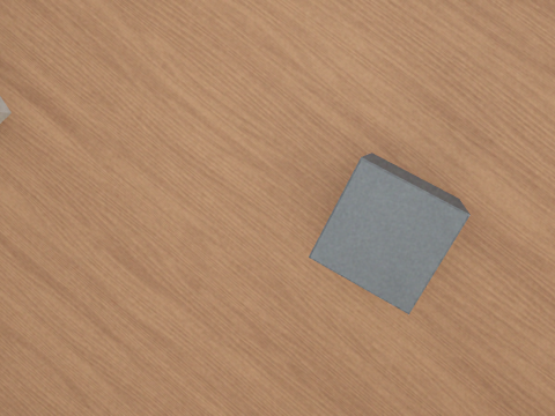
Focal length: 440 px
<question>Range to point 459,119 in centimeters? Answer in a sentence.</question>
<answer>Its depth is about 23.6 cm.</answer>
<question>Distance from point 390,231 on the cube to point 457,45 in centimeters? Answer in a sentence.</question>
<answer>I'd say 11.2 cm.</answer>
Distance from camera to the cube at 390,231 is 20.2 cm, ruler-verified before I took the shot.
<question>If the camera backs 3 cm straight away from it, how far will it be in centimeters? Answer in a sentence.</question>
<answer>That comes to 23.2 cm.</answer>
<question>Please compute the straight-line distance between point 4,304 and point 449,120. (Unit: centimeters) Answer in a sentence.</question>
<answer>It comes to 34.6 cm.</answer>
